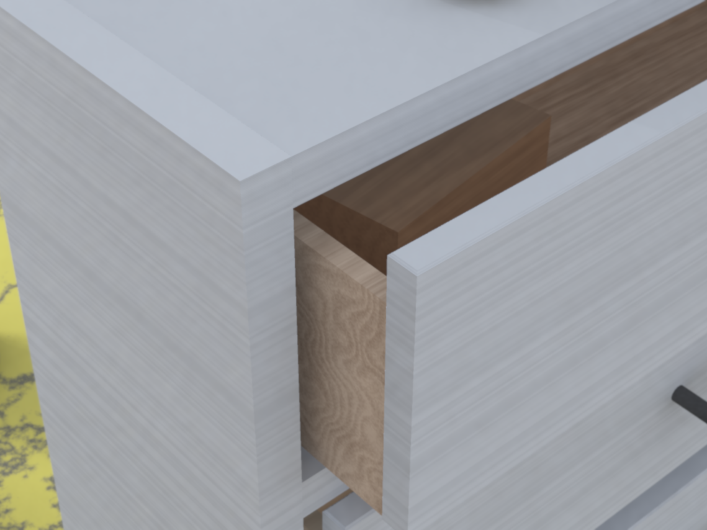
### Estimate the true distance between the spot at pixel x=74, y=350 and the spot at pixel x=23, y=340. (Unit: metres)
0.627 metres

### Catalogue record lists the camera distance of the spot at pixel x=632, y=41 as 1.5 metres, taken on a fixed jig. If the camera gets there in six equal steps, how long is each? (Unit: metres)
0.25 metres

